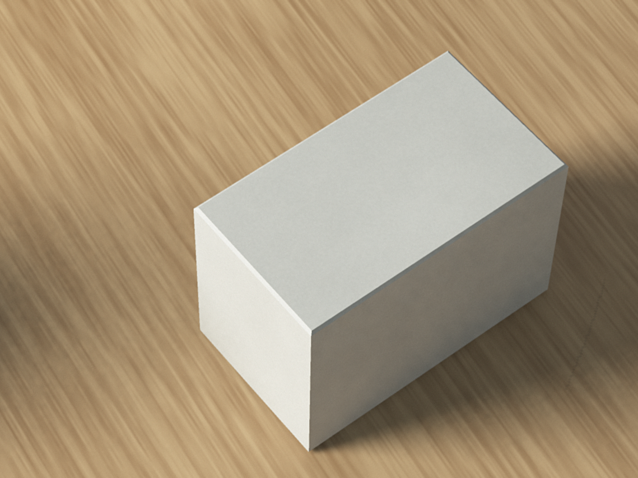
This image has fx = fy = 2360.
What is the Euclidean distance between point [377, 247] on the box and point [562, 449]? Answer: 8 centimeters
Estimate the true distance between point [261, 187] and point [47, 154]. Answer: 9.9 centimeters
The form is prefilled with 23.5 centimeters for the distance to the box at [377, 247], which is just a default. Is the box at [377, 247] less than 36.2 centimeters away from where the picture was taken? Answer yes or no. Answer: no
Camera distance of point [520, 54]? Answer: 68.7 centimeters
